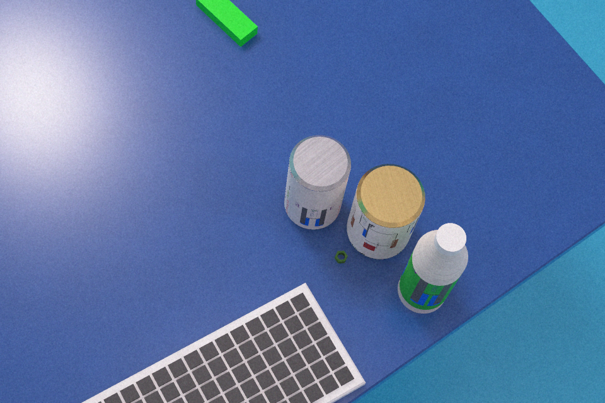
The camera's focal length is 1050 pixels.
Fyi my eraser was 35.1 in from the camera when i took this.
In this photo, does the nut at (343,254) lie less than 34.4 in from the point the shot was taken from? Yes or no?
No
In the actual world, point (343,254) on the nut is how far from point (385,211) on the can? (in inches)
4.4 in
